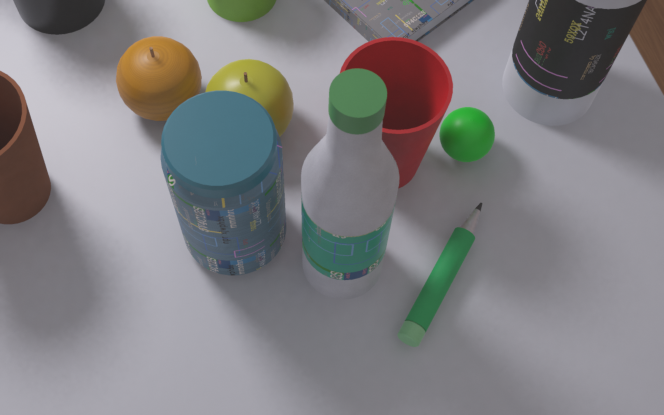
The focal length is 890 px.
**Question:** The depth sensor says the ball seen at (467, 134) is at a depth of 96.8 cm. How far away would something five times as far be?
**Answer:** 484 cm

